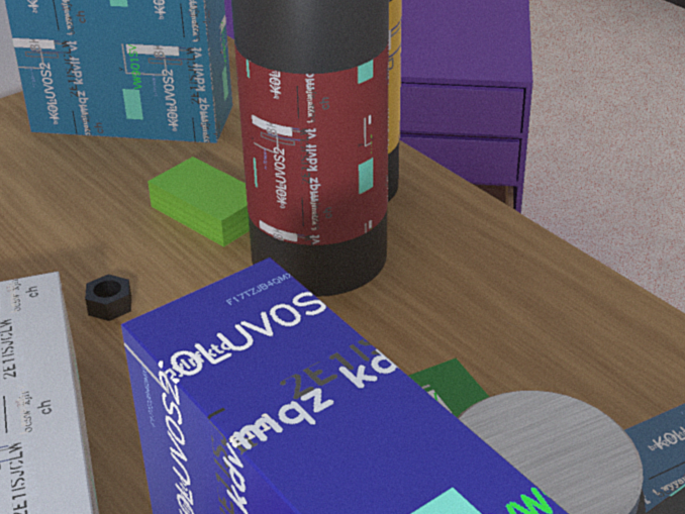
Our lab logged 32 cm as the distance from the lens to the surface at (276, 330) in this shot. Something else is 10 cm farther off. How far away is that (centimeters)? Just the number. 42
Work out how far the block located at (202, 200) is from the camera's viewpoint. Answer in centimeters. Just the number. 62.4
